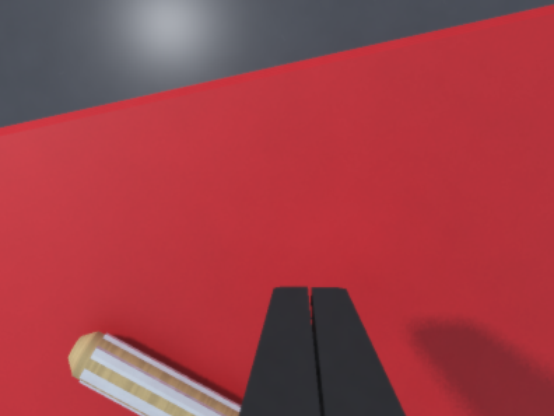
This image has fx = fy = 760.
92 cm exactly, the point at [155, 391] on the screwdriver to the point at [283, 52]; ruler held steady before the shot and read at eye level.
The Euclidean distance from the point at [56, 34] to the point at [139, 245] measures 96 cm.
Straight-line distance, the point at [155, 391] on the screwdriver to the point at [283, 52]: 92 cm.
